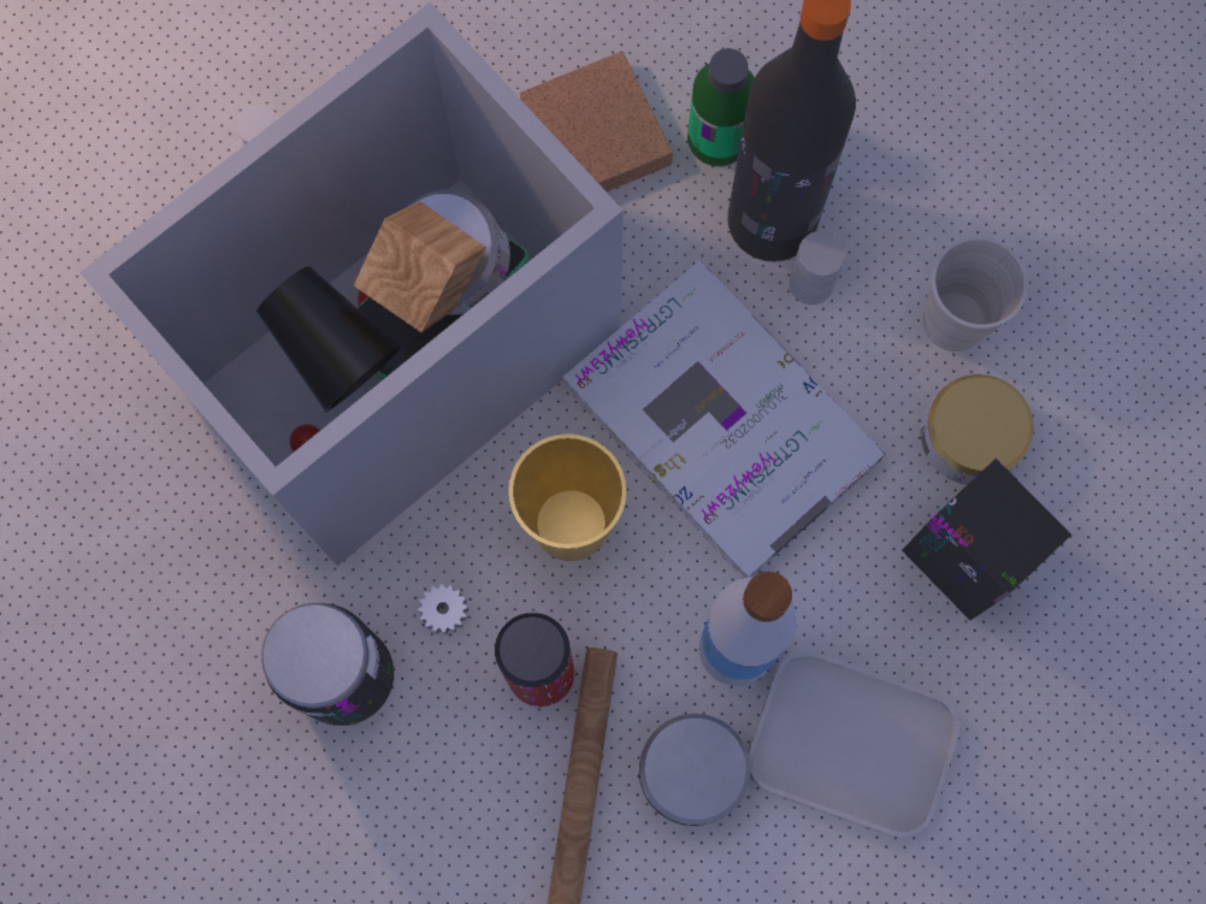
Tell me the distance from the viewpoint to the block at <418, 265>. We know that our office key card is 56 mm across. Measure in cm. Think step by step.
Actual size ~ 6.8 cm
Edge pixels: (377, 237), (461, 294)
Size in pixels = sqrt((461 - 377)**2 + (294 - 237)**2) = 102 px
Focal length ~ 1410 px
Depth = focal length * actual size / size in pixels = 1410 * 6.8 / 102 = 94.0 cm
